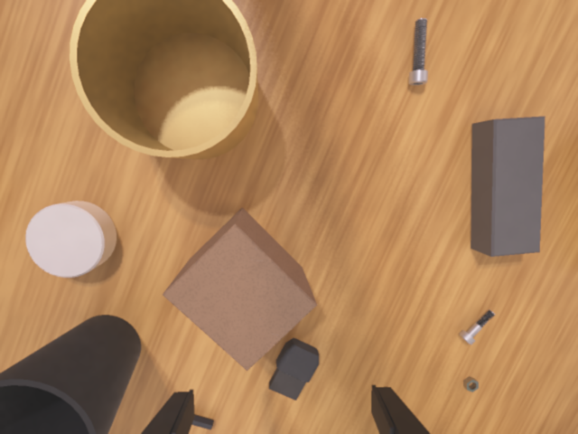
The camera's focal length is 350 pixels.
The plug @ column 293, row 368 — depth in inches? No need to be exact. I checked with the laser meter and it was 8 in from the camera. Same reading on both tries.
That's given as 8 in.
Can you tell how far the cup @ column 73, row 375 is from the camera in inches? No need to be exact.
It's 6 in away.
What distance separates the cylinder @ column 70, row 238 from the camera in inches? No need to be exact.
7 in from the camera.
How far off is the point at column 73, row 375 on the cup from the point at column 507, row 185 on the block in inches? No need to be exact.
Straight line: 9 in.
